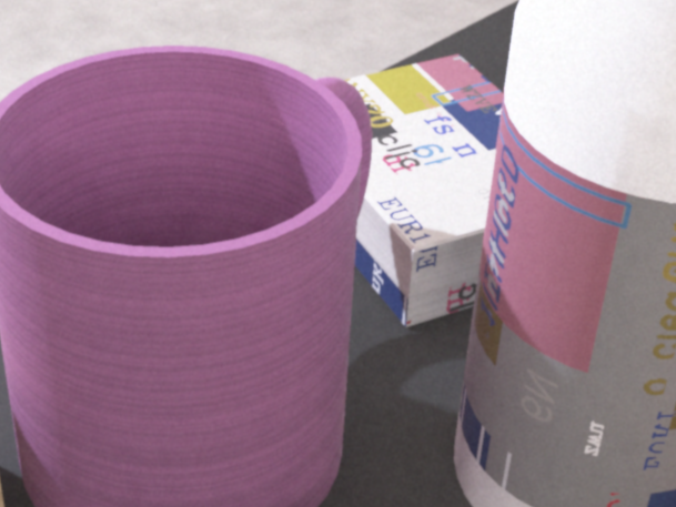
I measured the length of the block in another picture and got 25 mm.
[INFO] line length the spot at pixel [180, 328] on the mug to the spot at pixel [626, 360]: 91 mm.
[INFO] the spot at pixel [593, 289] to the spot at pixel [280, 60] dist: 1518 mm.
